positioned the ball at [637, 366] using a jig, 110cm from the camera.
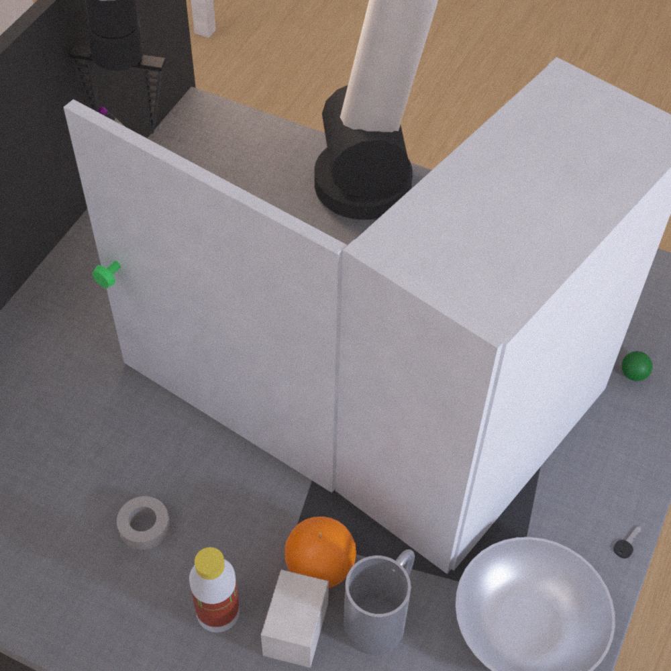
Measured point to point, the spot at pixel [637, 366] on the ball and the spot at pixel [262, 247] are 46.1cm apart.
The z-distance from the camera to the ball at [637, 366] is 110cm.
